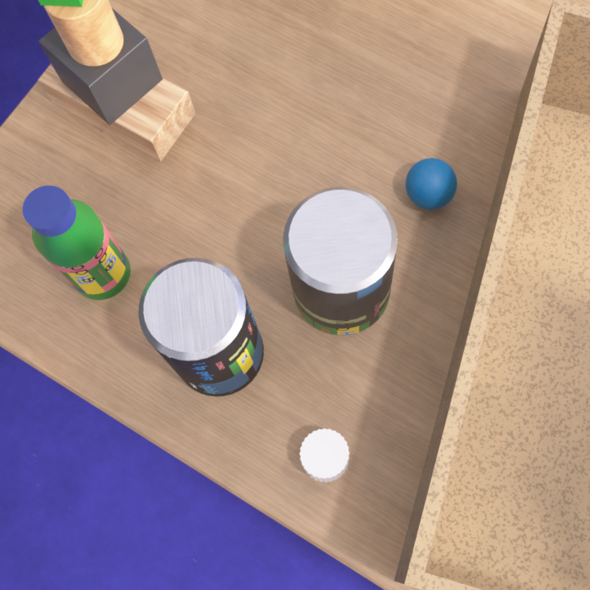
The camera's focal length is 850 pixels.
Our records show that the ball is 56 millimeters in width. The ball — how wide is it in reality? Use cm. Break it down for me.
Actual span ≈ 5.6 cm (your figure)
There's nothing to calculate: the width is 5.6 cm.
